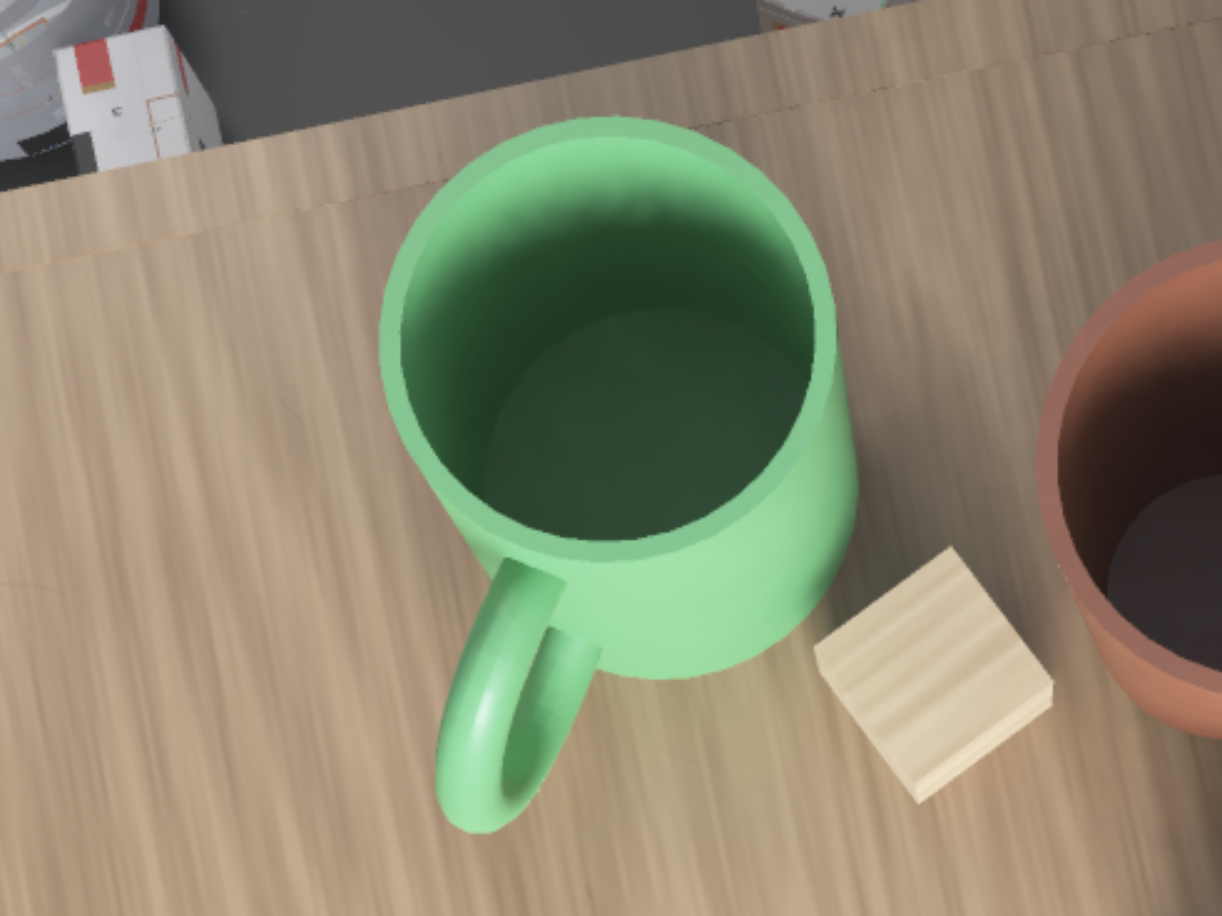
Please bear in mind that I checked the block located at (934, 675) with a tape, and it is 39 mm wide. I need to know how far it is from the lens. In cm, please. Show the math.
Actual size ≈ 3.9 cm (from the question)
Endpoints: (861, 728), (1007, 620)
Apparent size = √((1007 − 861)² + (728 − 620)²) = 182 px
Focal length ≈ 4380 px
Distance from the camera = focal length × actual size / apparent size = 4380 × 3.9 / 182 = 93.9 cm
